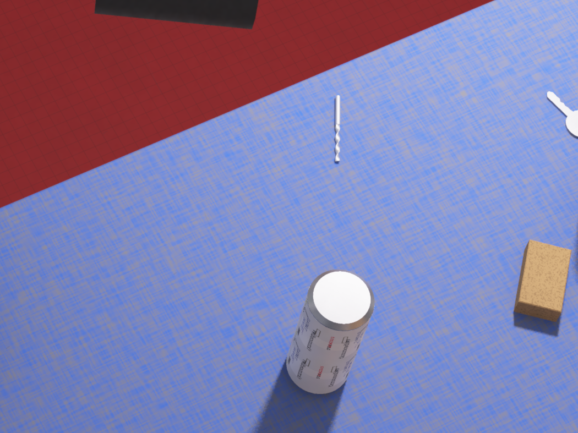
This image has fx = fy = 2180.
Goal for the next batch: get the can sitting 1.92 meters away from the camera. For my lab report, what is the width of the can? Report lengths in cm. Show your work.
Distance ≈ 172.2 cm
Endpoints: (299, 319), (360, 343)
Apparent size = sqrt((360 - 299)^2 + (343 - 319)^2) = 66 px
True size = distance * apparent size / focal length = 172.2 * 66 / 2180 = 5.2 cm
